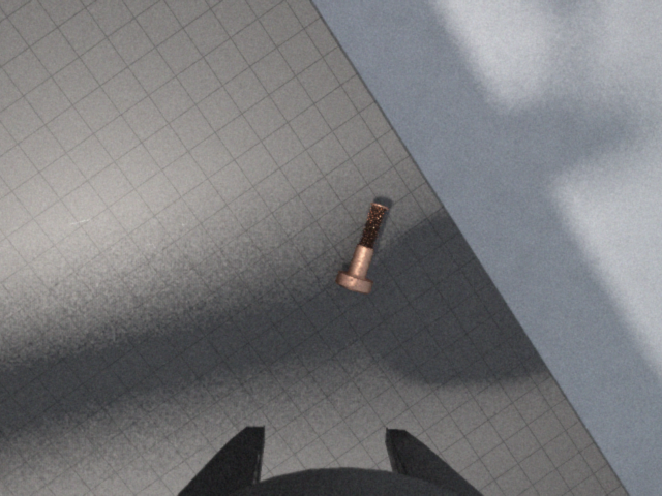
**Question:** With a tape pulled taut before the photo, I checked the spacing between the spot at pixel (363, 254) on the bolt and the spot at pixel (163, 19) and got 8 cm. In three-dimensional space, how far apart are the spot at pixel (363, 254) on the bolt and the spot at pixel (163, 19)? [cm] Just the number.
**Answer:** 8

